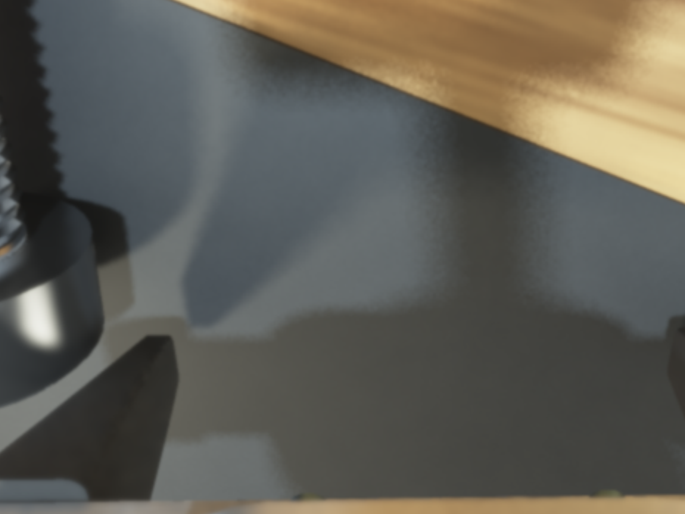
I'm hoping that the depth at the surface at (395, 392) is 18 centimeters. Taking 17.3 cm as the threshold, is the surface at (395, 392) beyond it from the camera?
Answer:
No.
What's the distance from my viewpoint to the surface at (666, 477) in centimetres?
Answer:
I'd estimate 15.7 cm.
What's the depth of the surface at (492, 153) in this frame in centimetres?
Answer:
Estimated at 12.3 cm.
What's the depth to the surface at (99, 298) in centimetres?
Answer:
I'd say 12.3 cm.
